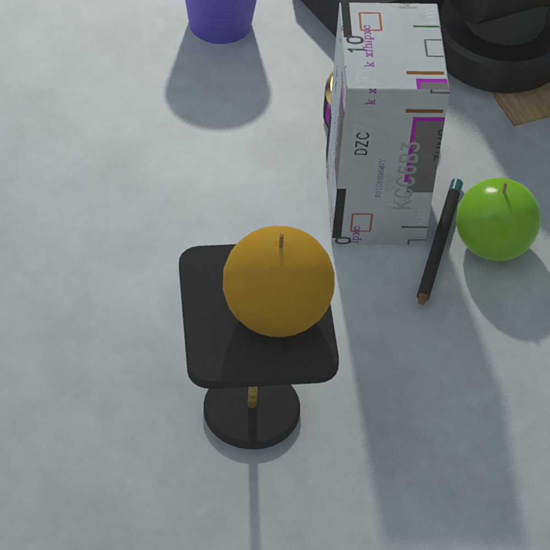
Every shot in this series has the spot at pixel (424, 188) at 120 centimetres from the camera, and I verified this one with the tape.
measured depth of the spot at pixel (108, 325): 118.3 centimetres
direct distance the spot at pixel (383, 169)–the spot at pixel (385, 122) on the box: 4.5 centimetres
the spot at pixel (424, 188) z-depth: 120 centimetres
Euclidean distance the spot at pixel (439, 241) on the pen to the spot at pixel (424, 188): 5.3 centimetres
